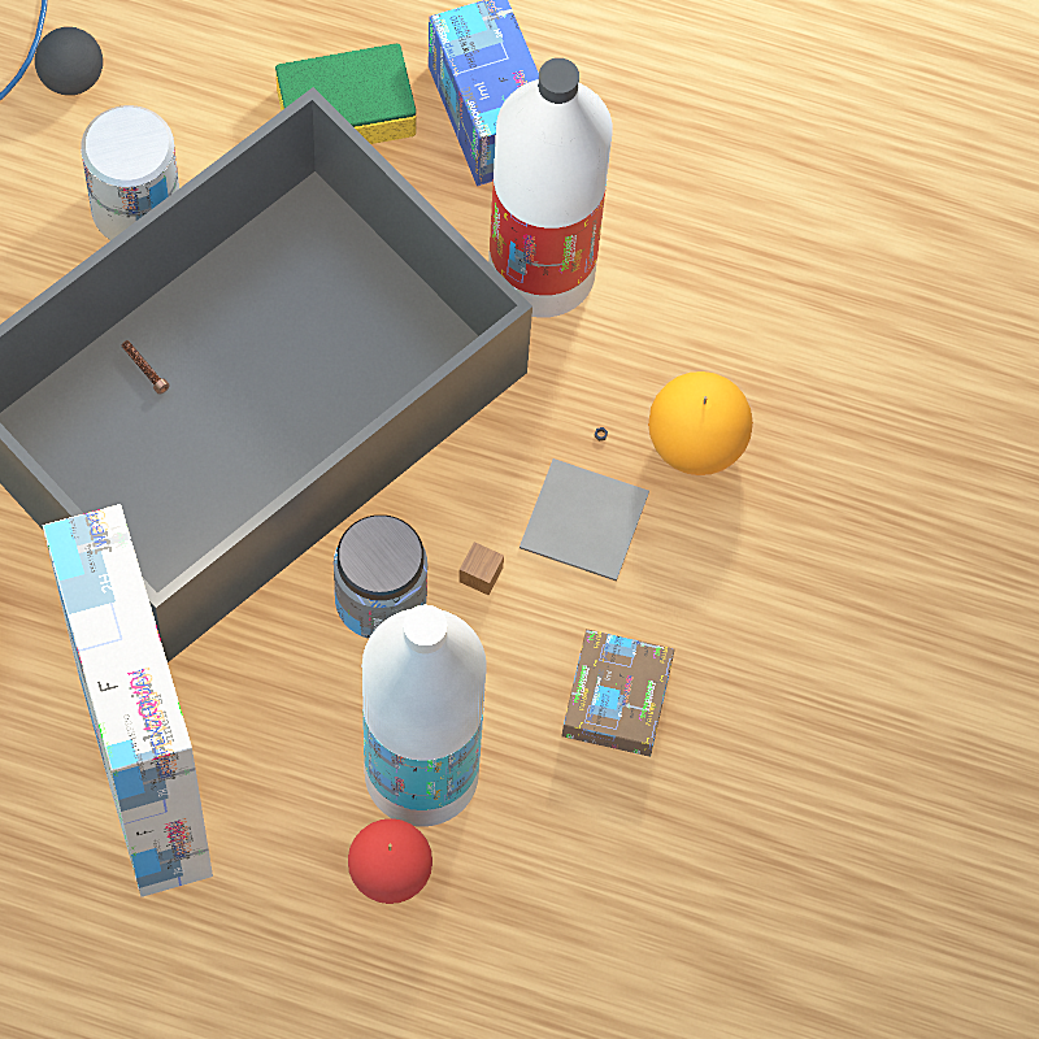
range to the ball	9.2 feet
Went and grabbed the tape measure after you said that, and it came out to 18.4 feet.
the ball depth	18.4 feet
